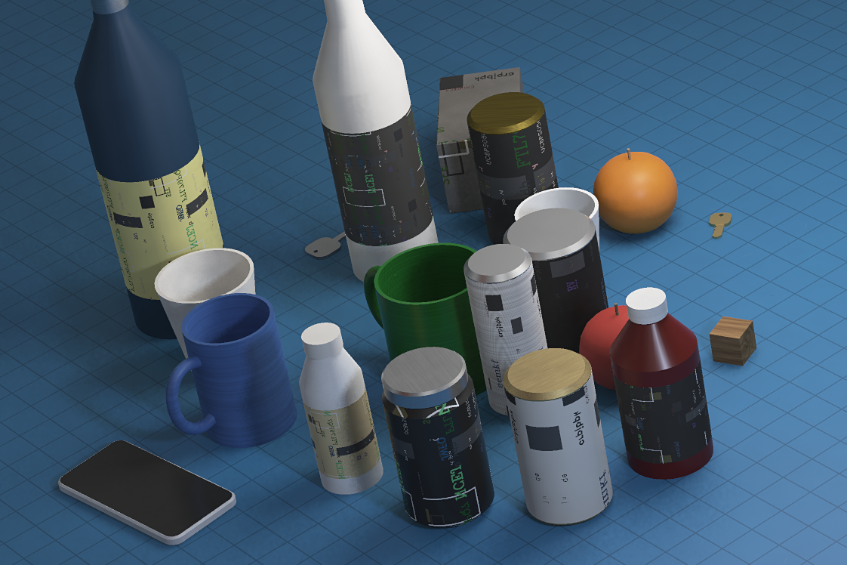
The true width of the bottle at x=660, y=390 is 0.07 meters.
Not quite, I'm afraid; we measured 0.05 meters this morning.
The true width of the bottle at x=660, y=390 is 0.05 meters.
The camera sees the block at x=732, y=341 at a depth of 2.08 meters.
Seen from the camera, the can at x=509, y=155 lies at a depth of 2.2 meters.
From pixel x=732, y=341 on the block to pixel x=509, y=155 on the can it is 0.21 meters.
